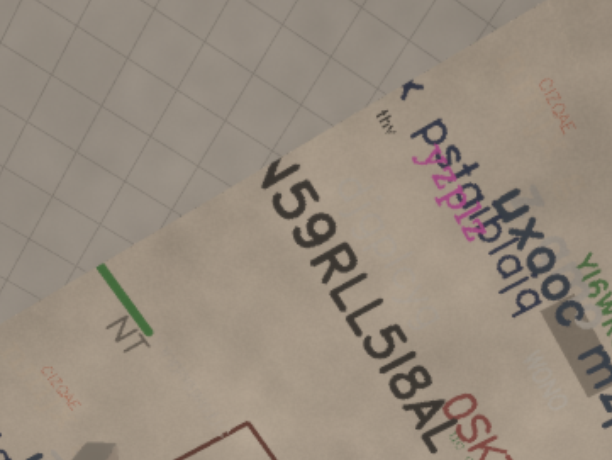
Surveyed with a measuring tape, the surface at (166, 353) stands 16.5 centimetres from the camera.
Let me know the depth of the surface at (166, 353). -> 16.5 centimetres
